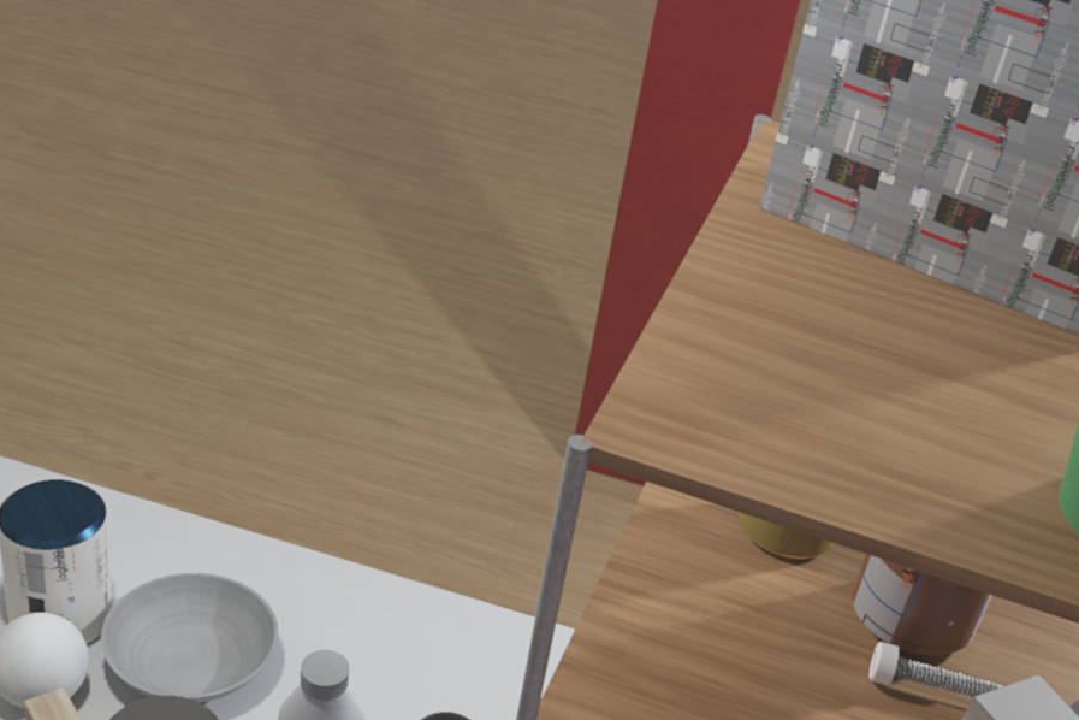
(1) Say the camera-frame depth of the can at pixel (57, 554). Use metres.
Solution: 1.038
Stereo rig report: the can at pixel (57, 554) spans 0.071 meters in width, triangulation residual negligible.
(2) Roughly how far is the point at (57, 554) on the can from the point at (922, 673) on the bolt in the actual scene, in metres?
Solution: 0.612
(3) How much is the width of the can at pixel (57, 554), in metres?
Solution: 0.071
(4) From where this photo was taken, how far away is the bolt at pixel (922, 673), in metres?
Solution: 0.704
